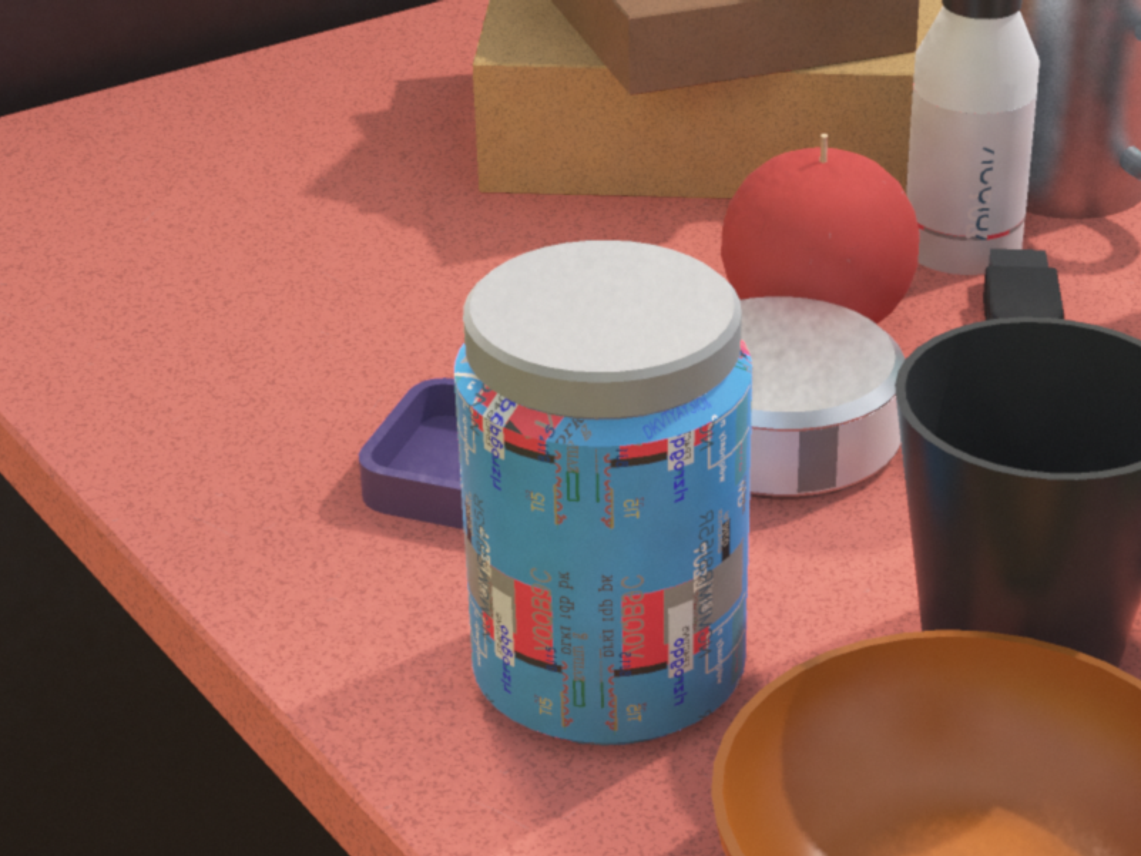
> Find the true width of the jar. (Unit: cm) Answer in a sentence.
The jar has a width of 8 centimeters.
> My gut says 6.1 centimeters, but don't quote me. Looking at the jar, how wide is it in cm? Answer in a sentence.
Width-wise, the jar comes in at 8 centimeters.
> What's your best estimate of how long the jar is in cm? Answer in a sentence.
Along its longest axis, the jar measures 14.5 centimeters.
